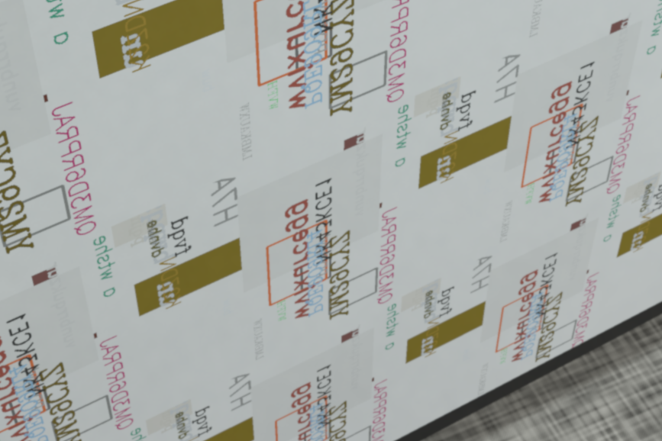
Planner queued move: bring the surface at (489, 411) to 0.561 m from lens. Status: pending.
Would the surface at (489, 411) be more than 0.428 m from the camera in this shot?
Yes.
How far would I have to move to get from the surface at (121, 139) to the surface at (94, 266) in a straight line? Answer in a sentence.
In the real scene, the surface at (121, 139) and the surface at (94, 266) are separated by 0.041 m, point to point.
